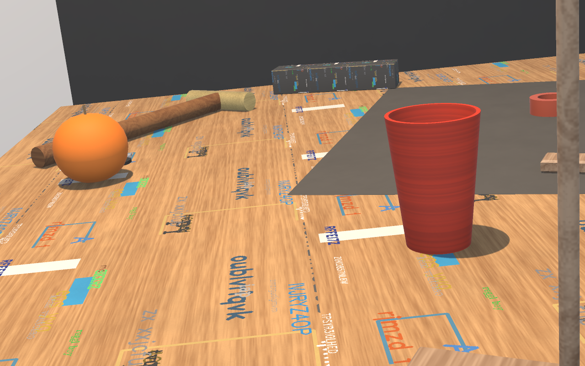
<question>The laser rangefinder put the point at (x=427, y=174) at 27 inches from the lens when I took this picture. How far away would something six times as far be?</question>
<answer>162 inches.</answer>
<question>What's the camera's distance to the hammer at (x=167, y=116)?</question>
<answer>51.7 inches.</answer>
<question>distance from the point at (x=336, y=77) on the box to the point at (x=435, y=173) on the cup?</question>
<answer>32.2 inches.</answer>
